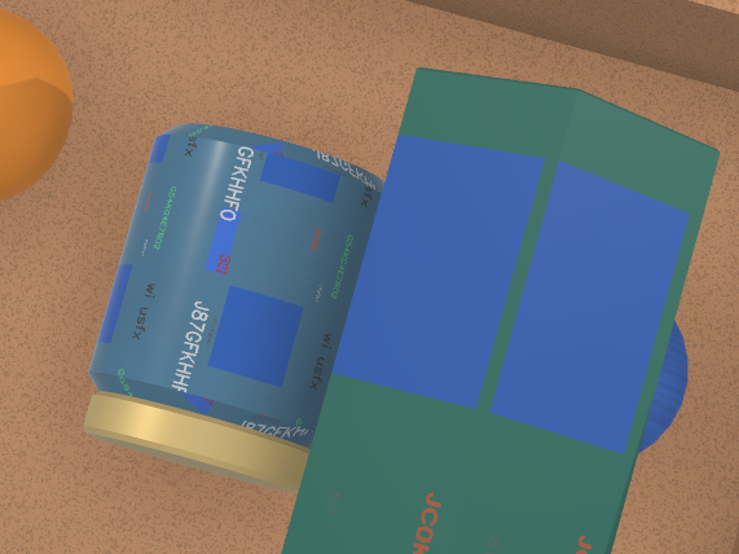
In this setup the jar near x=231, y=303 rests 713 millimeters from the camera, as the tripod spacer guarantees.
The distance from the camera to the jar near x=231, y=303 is 713 millimeters.
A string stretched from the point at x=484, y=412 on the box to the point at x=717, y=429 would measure 127 millimeters.
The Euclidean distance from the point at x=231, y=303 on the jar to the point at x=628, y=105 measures 135 millimeters.
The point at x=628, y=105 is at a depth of 786 millimeters.
